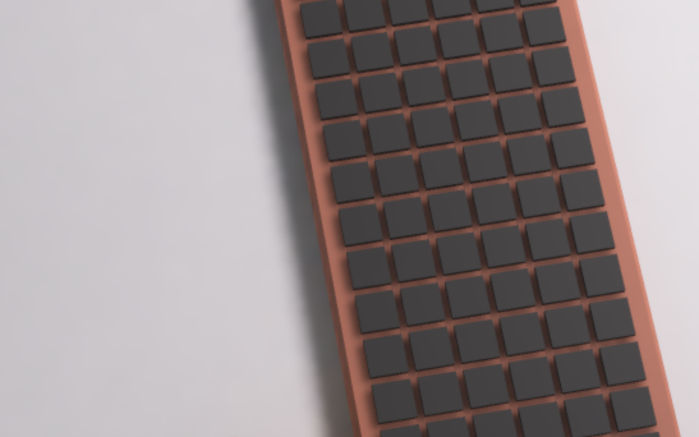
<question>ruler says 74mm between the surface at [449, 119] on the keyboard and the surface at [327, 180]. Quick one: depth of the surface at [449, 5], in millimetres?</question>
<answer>1182mm</answer>
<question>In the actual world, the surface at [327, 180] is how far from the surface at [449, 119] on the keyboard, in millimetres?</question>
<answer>74mm</answer>
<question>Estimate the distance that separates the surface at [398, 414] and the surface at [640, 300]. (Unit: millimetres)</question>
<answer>143mm</answer>
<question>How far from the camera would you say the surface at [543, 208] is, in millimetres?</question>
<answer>1147mm</answer>
